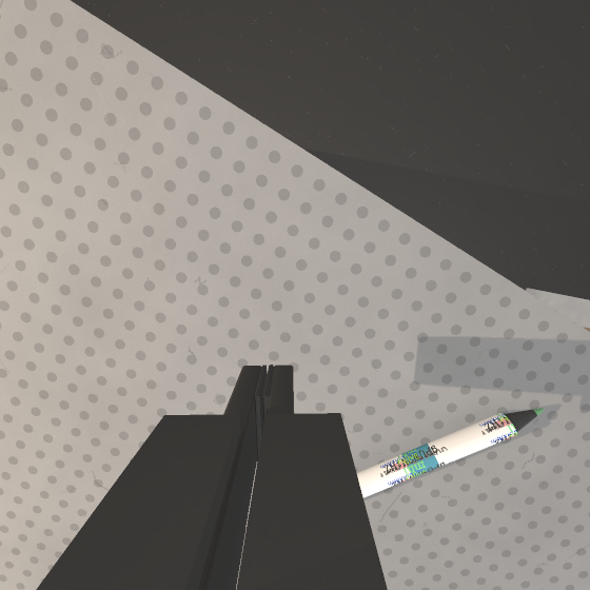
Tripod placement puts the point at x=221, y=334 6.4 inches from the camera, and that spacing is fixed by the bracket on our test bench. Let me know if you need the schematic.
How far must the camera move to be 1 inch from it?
5.4 inches

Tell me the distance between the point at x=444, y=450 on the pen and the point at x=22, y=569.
approximately 11.7 inches

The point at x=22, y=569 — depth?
approximately 7.7 inches

